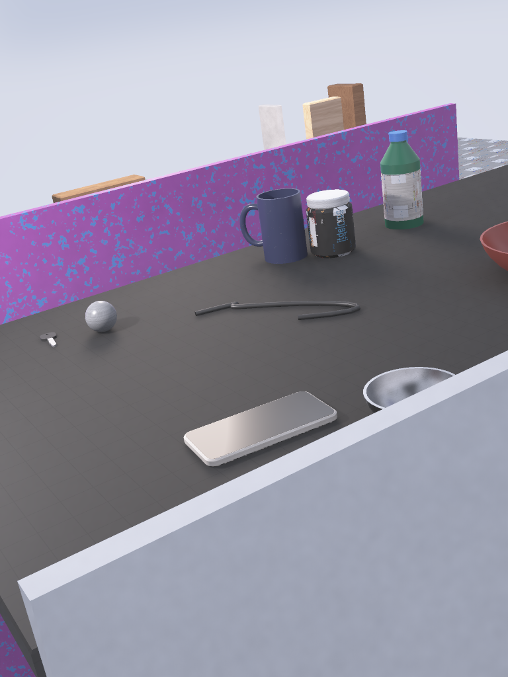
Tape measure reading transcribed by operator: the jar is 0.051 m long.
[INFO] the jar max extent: 0.051 m
